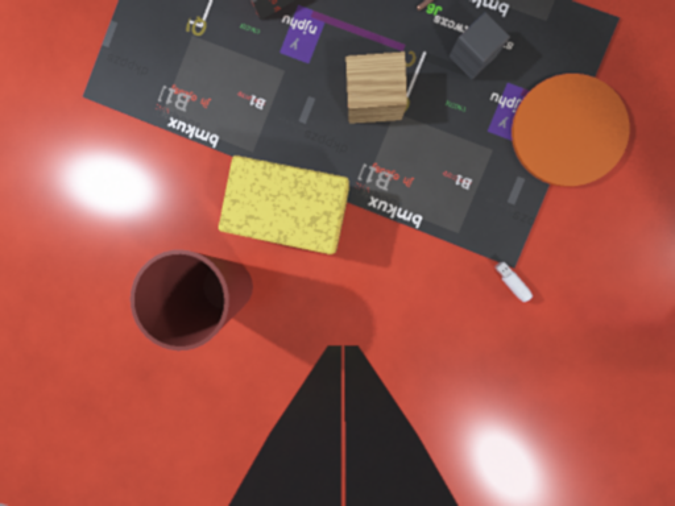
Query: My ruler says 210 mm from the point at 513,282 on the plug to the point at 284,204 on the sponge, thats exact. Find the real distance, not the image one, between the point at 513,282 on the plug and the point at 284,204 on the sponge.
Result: 210 mm
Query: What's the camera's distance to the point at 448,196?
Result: roughly 299 mm
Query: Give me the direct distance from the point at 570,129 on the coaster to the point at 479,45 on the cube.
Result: roughly 111 mm
